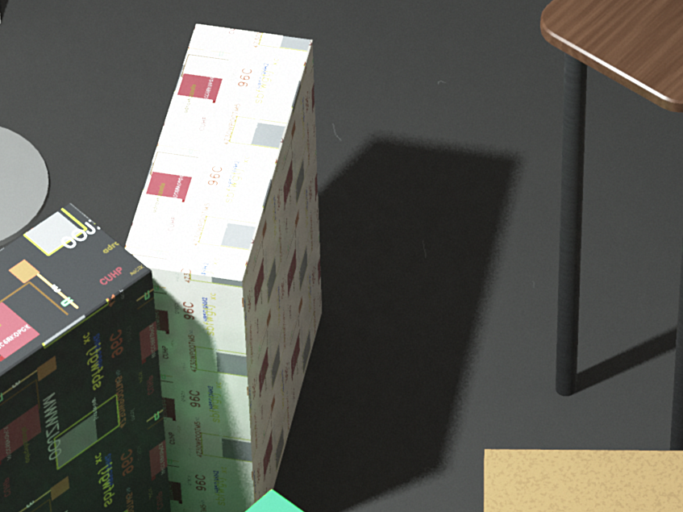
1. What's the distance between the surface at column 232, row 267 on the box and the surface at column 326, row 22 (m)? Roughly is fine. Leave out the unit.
0.4
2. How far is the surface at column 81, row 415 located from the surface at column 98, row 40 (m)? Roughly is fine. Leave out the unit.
0.4
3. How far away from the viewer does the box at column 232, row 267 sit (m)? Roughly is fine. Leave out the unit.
2
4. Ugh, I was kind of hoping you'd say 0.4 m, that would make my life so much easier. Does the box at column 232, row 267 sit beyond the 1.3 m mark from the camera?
Yes
